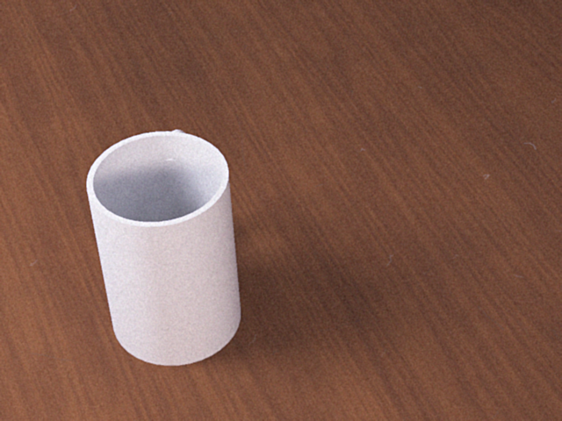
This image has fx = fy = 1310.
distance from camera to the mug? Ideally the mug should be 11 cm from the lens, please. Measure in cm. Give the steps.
Real size ≈ 7.3 cm
Opposite edges: (101, 259), (234, 237)
Apparent size = √((234 − 101)² + (259 − 237)²) = 135 px
Depth = focal length × real size ÷ apparent size = 1310 × 7.3 ÷ 135 = 70.8 cm
